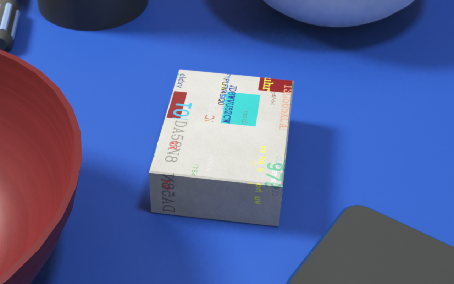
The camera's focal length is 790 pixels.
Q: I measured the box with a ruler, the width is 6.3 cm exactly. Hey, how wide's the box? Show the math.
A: Physical span = 6.3 cm (your figure)
There's nothing to calculate: the width is 6.3 cm.
